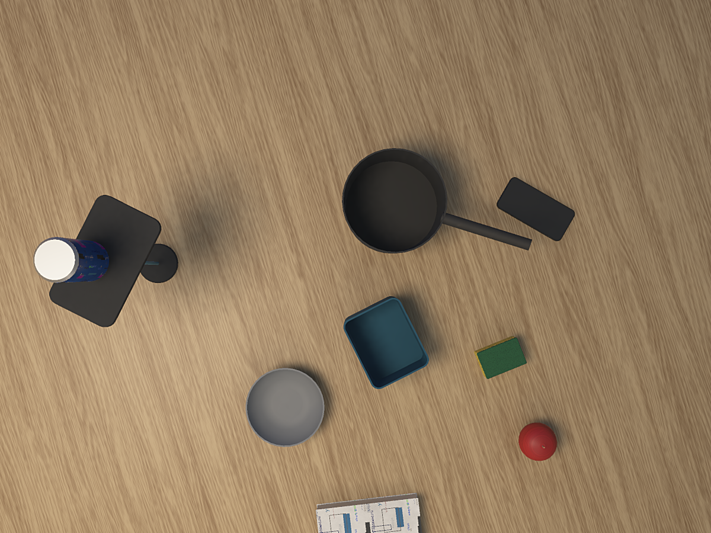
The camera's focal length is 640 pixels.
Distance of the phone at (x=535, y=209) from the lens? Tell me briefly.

Somewhere near 52.2 inches.

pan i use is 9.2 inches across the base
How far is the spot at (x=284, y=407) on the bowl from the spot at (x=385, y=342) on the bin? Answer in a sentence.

I'd say 9.7 inches.

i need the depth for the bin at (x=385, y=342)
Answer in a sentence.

The bin at (x=385, y=342) sits about 52.3 inches away.

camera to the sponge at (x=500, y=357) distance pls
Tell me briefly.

51 inches.

